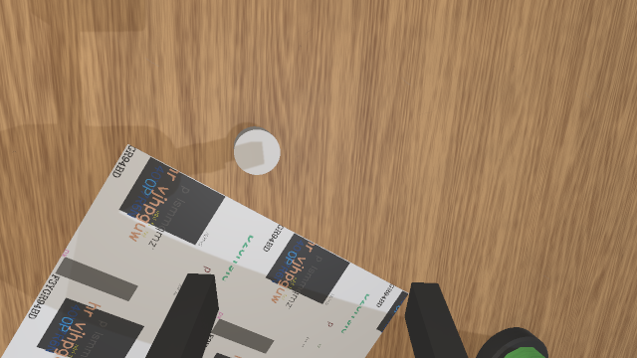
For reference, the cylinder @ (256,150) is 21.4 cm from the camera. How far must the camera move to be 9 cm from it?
Going by the figure you gave, it's 12.4 cm.
